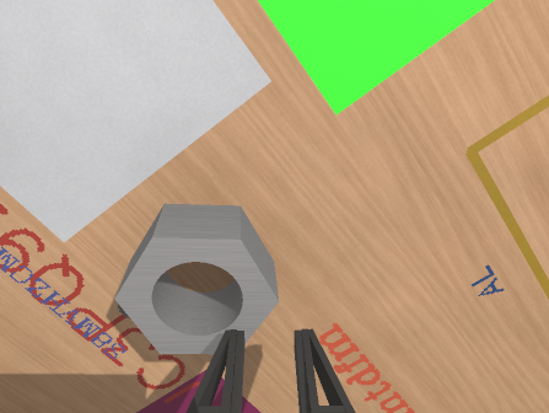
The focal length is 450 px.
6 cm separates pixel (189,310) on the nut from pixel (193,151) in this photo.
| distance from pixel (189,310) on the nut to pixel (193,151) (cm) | 6 |
